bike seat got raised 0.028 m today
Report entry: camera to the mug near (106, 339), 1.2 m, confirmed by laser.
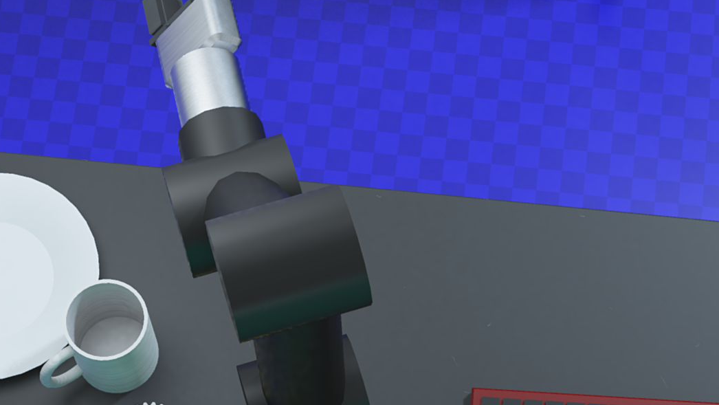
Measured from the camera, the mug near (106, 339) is 1.2 m away.
